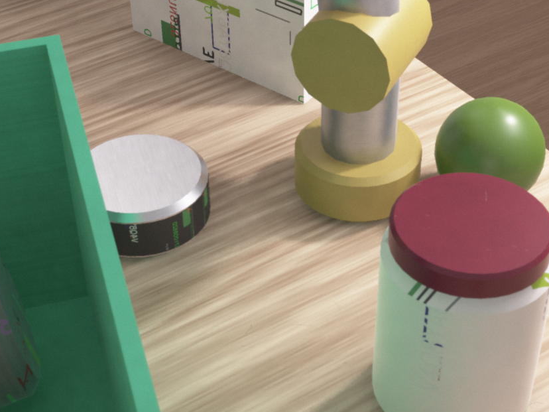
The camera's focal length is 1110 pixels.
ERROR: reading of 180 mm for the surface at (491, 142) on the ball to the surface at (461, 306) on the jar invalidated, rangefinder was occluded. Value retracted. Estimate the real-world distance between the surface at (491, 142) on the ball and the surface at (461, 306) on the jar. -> Around 186 mm.
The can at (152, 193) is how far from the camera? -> Around 656 mm.
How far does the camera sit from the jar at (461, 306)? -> Around 491 mm.
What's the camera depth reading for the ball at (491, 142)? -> Around 652 mm.
